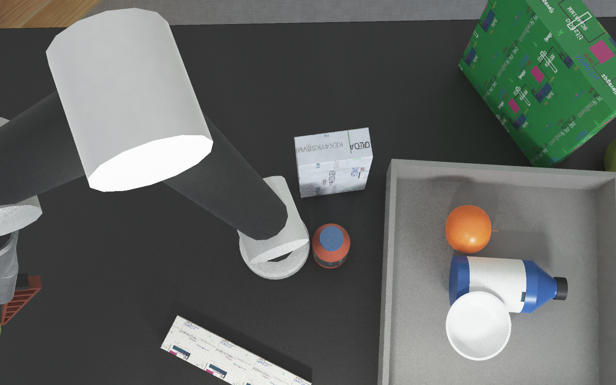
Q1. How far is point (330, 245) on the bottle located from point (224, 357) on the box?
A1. 20.6 cm

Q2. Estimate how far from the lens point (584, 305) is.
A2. 104.1 cm

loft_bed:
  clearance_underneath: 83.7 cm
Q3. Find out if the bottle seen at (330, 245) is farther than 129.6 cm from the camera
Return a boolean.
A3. False

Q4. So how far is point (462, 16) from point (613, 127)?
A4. 108.1 cm

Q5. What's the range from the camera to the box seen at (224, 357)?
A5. 100 cm

